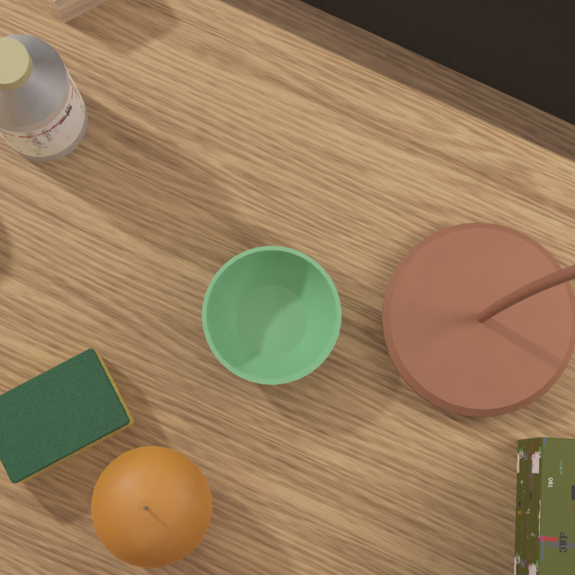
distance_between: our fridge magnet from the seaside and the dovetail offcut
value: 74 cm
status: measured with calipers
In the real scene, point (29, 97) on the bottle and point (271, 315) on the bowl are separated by 23 cm, point to point.
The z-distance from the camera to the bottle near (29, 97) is 85 cm.
